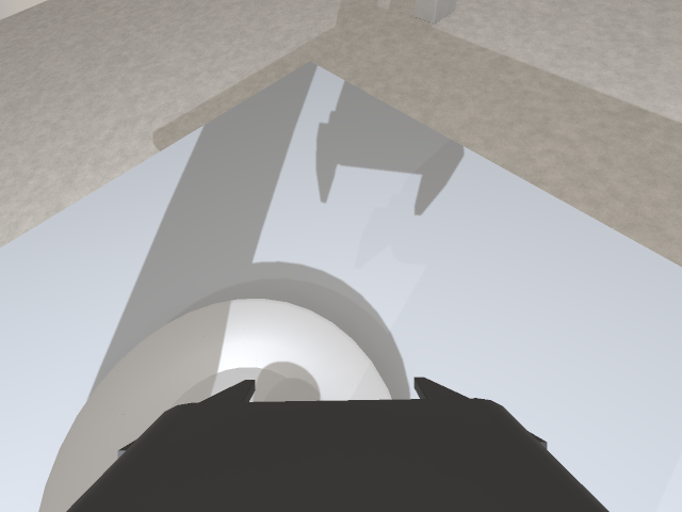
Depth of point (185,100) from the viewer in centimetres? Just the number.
199.8
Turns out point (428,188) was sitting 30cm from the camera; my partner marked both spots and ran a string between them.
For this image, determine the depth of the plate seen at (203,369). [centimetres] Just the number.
23.2
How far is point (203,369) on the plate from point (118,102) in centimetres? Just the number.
232.4
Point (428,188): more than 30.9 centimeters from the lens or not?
no
